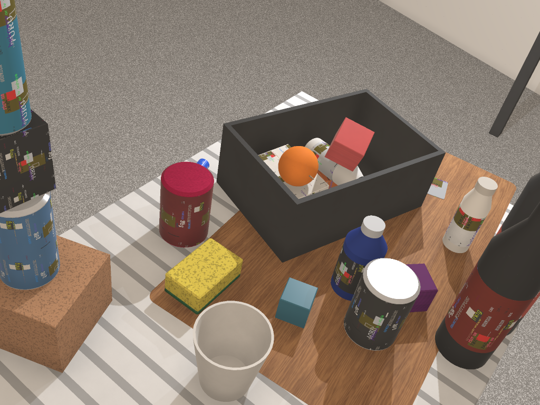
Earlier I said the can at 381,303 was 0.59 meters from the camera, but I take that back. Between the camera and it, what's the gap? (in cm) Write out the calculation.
Real size: about 7.1 cm
Edges: (355, 291), (406, 317)
Apparent size = sqrt((406 - 355)^2 + (317 - 291)^2) = 57 px
Focal length: about 580 px
Depth = focal length * real size / apparent size = 580 * 7.1 / 57 = 72.2 cm
